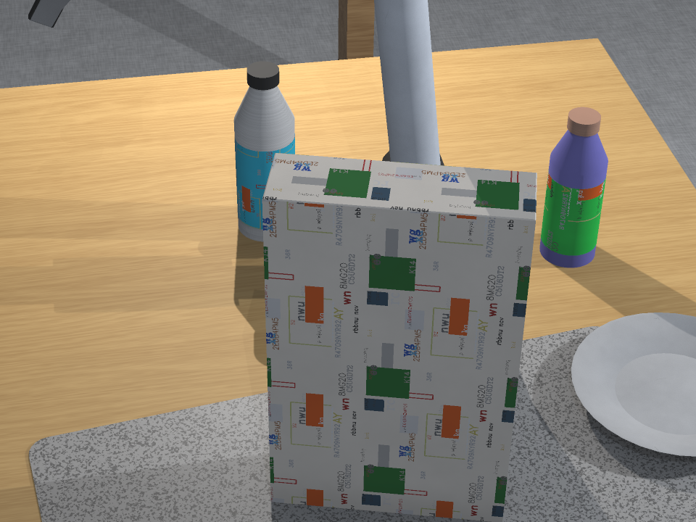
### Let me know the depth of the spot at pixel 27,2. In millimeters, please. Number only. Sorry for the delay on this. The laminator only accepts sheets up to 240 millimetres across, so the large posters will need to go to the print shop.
3247

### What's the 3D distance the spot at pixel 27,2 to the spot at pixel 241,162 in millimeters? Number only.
1982

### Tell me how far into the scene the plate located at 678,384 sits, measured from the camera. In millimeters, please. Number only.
1296

